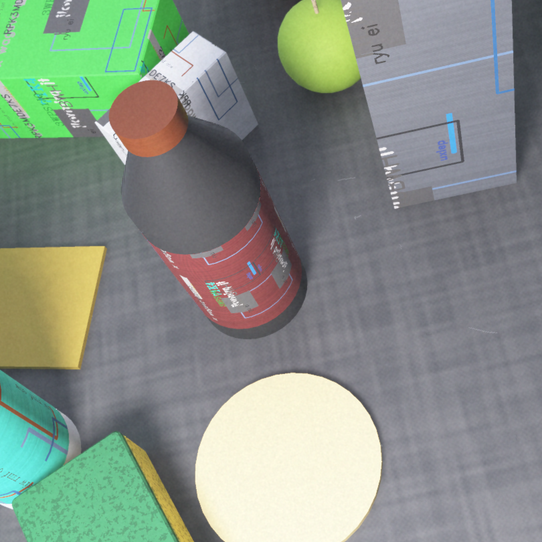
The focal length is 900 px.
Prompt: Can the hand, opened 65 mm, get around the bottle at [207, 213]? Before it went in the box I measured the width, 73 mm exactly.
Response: No.

